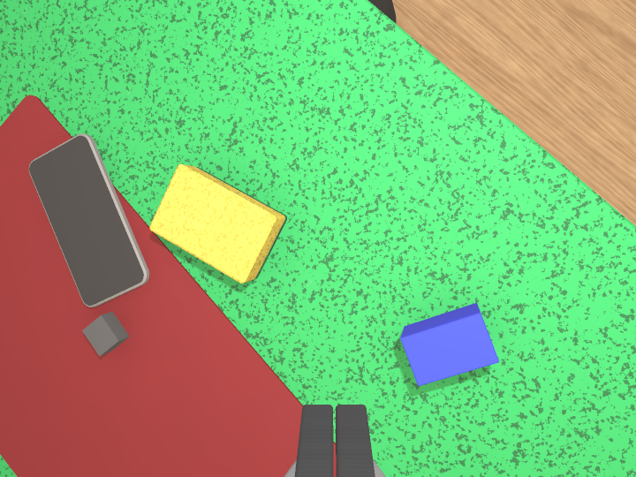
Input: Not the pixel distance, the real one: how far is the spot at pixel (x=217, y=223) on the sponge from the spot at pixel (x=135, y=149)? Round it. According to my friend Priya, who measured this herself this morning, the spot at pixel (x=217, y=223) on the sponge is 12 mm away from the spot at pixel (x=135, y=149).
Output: It looks closer to 12 cm, so I'd double-check that 12 mm.
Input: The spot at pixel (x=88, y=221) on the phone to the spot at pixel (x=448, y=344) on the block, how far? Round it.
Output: 34 cm
